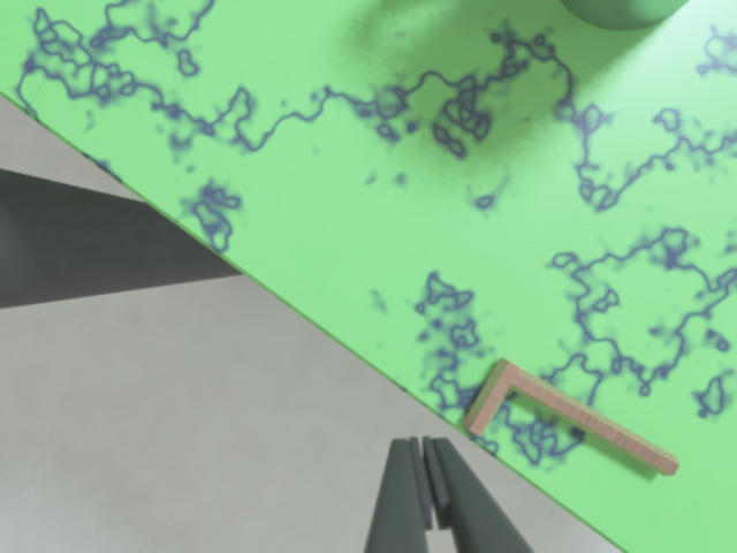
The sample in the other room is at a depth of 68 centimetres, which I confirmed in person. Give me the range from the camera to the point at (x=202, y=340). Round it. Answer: 111 centimetres
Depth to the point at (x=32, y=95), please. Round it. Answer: 20 centimetres
